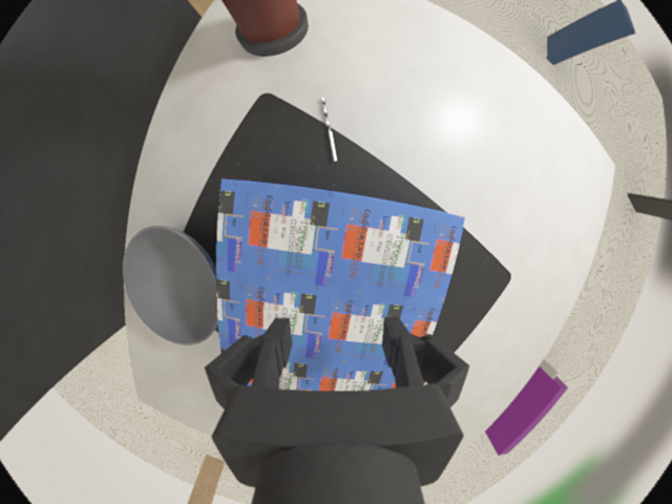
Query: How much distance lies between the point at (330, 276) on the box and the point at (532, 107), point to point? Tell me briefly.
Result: About 0.38 meters.
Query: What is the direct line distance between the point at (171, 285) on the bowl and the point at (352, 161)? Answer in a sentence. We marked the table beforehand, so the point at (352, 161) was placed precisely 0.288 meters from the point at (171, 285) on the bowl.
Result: No need to estimate: it's 0.288 meters.
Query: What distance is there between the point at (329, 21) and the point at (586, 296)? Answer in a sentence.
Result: It comes to 2.682 meters.
